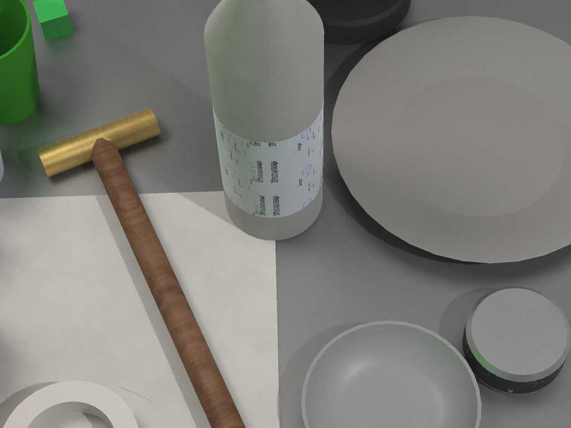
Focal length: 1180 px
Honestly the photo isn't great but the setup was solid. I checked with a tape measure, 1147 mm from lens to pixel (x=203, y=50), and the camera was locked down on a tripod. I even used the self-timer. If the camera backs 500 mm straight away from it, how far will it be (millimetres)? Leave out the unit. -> 1647
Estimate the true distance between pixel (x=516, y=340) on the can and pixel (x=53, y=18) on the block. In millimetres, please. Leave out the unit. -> 537
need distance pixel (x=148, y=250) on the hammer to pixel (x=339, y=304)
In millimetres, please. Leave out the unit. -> 170
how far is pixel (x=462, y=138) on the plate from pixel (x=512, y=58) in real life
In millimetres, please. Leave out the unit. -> 101
